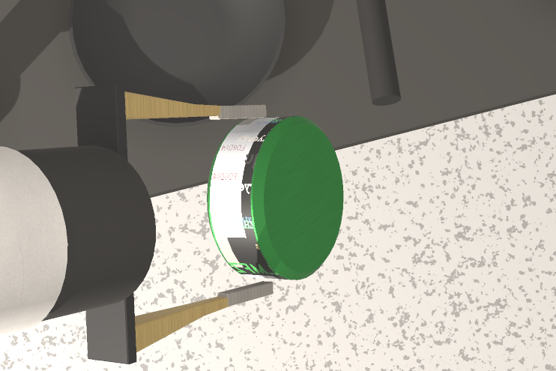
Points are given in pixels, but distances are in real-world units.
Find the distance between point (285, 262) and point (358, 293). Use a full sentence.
Measured in 3D, the distance from point (285, 262) to point (358, 293) is 43.9 inches.
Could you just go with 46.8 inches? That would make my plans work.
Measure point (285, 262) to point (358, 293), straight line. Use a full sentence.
Measured in 3D, the distance from point (285, 262) to point (358, 293) is 43.9 inches.
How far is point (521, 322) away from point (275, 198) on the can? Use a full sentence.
The segment joining point (275, 198) on the can and point (521, 322) has a length of 46.8 inches.
